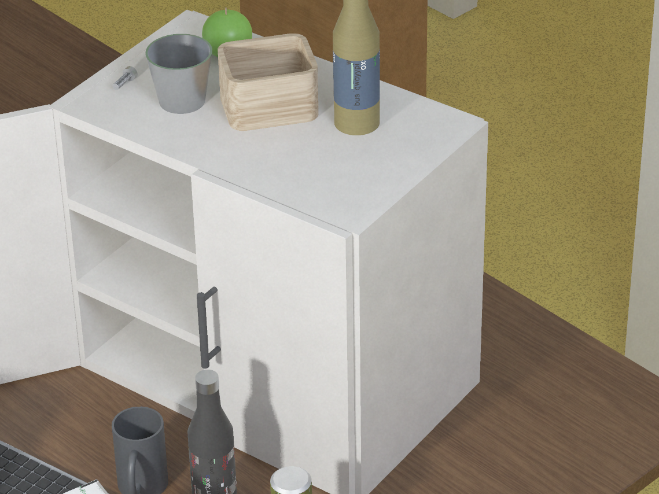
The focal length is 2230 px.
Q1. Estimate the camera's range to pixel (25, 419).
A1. 3.15 metres

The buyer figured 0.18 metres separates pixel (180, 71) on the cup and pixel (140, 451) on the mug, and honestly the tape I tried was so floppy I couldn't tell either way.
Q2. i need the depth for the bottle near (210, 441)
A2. 2.9 metres

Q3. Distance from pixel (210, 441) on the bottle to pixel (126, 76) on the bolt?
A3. 0.51 metres

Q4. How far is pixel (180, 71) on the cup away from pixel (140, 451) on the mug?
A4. 0.51 metres

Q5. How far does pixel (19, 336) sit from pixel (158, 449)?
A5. 0.32 metres

